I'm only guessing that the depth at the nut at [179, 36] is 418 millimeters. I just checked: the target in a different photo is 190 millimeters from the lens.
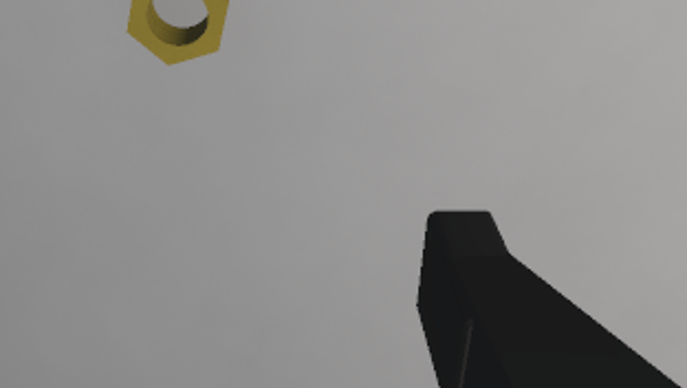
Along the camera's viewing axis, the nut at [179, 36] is 225 millimeters out.
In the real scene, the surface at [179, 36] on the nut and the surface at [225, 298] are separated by 102 millimeters, point to point.
